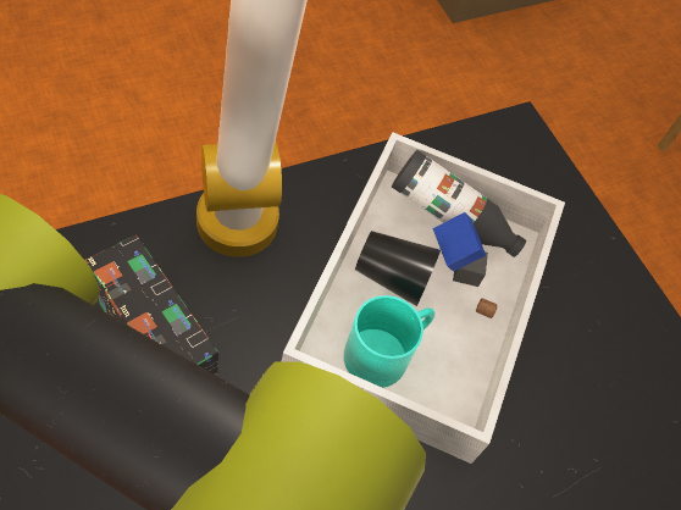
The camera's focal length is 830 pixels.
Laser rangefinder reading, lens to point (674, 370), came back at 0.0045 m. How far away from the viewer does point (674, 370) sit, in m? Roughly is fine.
About 1.13 m, going by the photo. Is 0.0045 m a typo?

